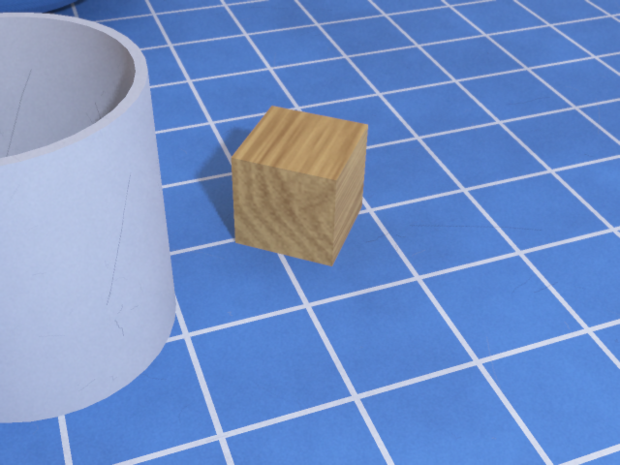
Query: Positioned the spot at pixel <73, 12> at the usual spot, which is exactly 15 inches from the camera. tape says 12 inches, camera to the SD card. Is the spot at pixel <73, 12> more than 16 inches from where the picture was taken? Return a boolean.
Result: false
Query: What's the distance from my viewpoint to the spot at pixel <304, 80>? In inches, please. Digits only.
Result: 13
